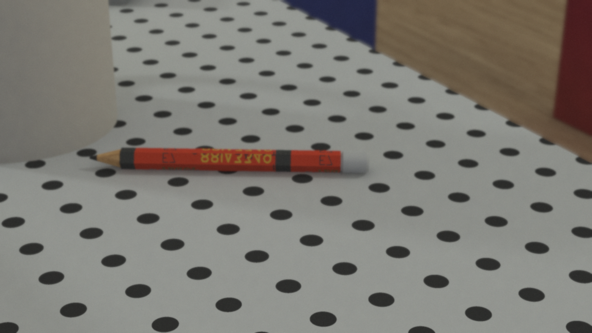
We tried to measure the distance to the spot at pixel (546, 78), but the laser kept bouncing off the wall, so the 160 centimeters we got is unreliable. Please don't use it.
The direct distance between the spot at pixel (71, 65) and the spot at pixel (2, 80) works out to 2.7 centimeters.
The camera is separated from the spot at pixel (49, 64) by 40.3 centimeters.
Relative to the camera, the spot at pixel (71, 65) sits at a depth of 41 centimeters.
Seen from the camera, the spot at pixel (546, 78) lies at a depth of 263.6 centimeters.
